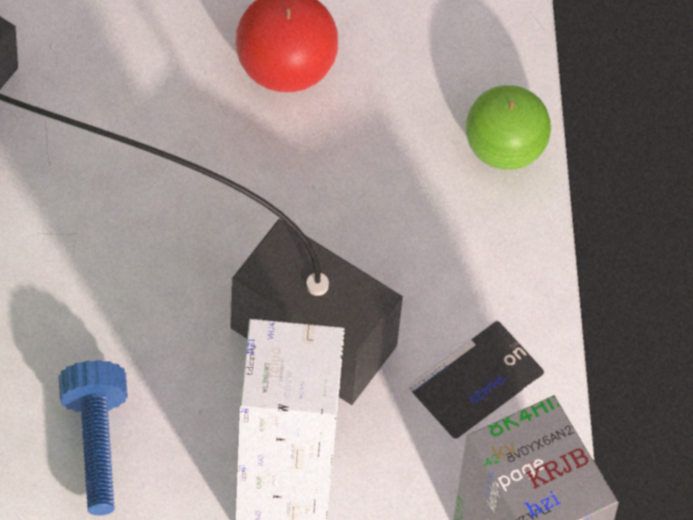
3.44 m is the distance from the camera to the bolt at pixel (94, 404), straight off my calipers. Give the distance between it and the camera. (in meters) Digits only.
3.44
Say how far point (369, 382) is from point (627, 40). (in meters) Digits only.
1.22
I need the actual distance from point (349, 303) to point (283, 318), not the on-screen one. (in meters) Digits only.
0.06
